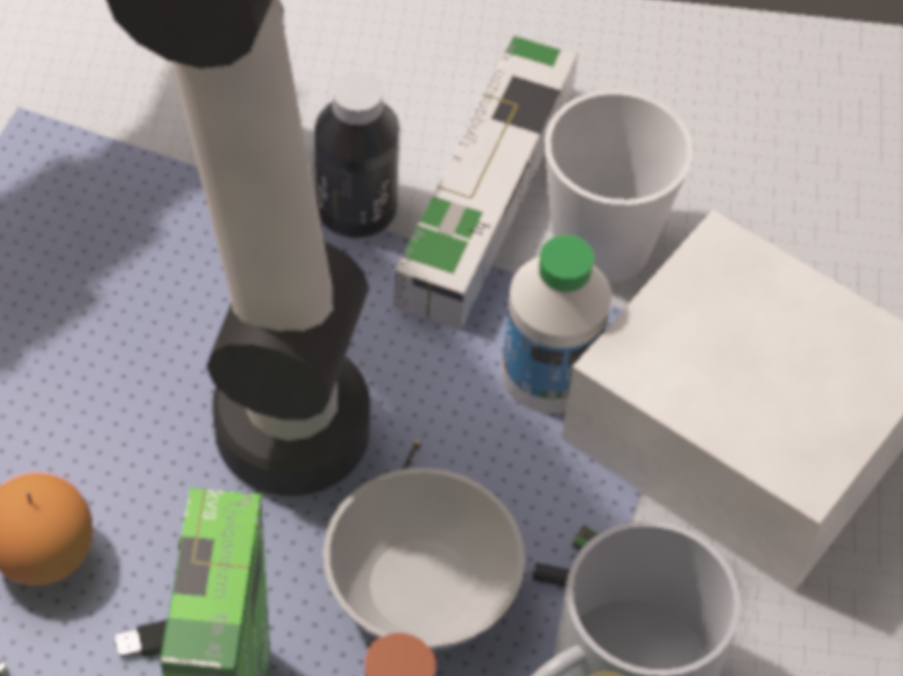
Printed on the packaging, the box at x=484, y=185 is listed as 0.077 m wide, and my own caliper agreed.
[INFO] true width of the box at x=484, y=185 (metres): 0.077
